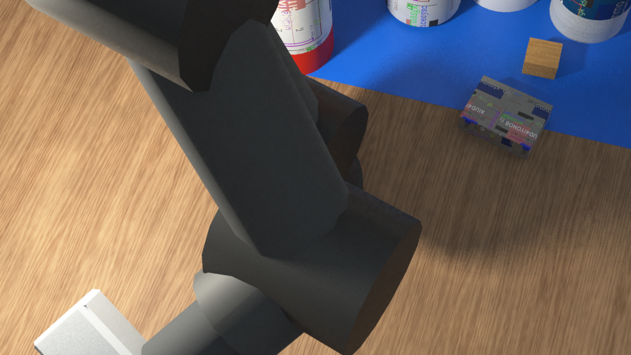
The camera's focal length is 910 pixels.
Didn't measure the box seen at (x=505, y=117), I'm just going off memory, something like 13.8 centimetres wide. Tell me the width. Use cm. 7.4 centimetres
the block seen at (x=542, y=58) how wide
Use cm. 3.2 centimetres
